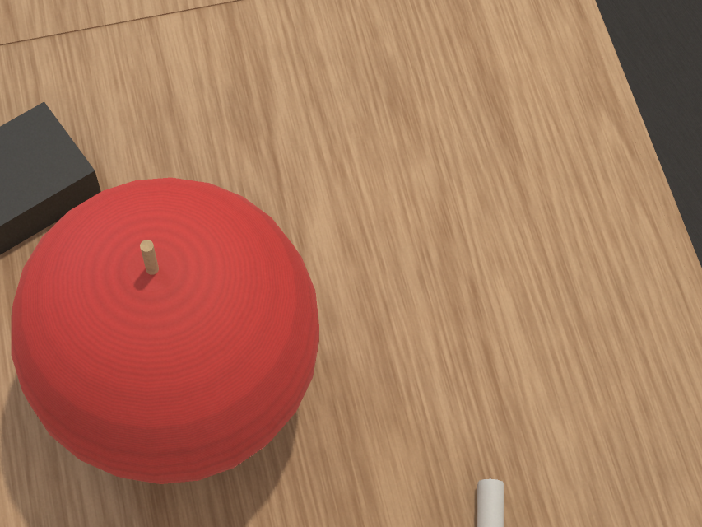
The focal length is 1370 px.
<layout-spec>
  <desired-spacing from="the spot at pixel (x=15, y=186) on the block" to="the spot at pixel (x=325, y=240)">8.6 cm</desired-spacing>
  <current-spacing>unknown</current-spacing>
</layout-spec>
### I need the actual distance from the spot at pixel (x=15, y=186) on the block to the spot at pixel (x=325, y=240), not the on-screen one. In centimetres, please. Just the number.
7.6

